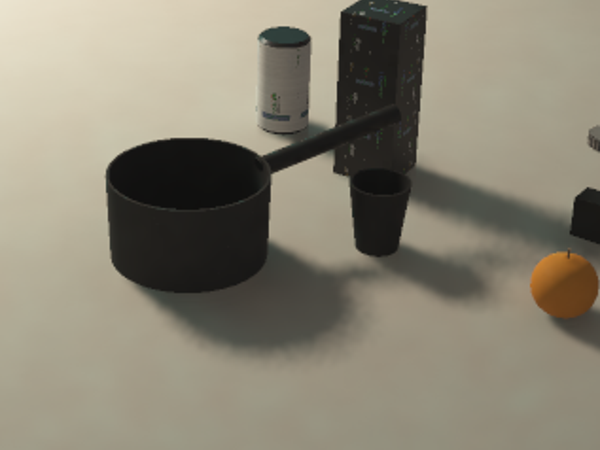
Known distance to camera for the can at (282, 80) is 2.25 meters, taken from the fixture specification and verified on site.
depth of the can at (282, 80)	2.25 meters
